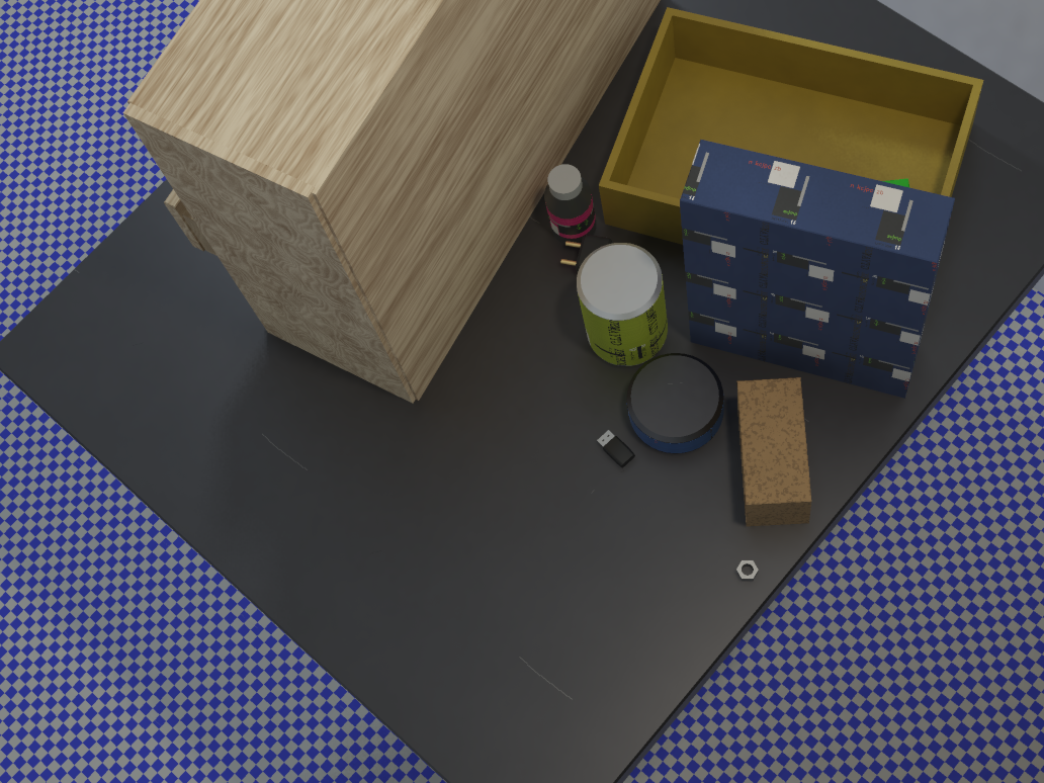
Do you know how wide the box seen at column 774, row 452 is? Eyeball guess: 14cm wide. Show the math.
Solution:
Depth ≈ 137.1 cm
Opposite edges: (740, 454), (806, 449)
Apparent span = √((806 − 740)² + (454 − 449)²) = 66 px
Focal length ≈ 1640 px
Real span = depth × apparent span / focal length = 137.1 × 66 / 1640 = 5.5 cm
